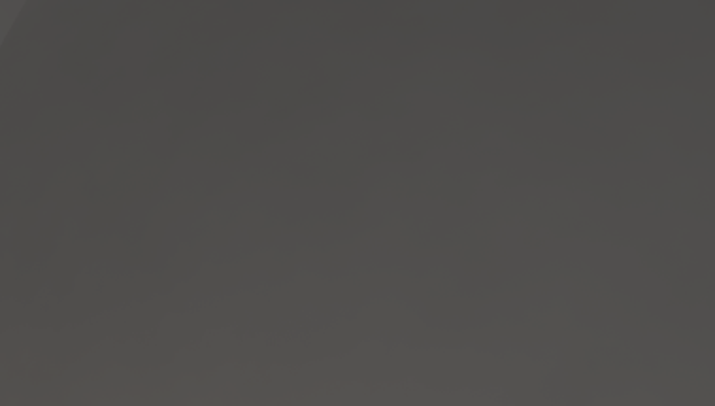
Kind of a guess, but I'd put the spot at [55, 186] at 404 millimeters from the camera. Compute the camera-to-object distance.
533 millimeters
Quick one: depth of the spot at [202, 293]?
445 millimeters
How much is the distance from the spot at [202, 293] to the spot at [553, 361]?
203 millimeters
